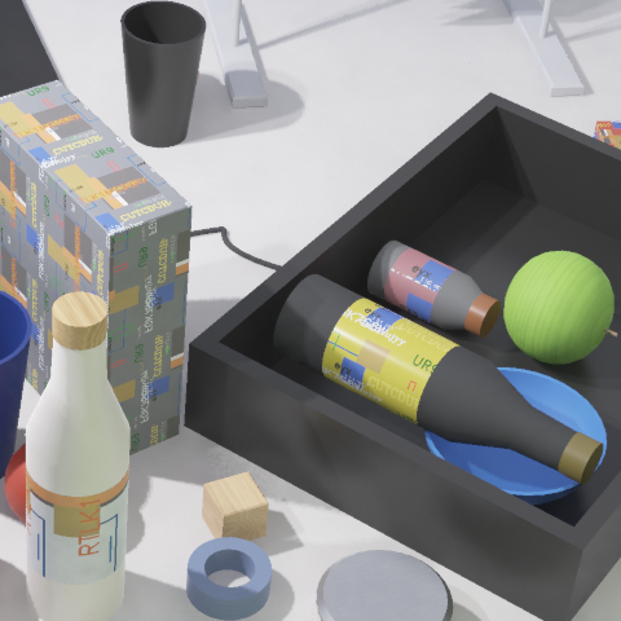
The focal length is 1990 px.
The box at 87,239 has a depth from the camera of 1.23 m.
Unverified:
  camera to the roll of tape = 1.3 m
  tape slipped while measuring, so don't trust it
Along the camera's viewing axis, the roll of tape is 1.23 m out.
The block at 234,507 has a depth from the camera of 1.27 m.
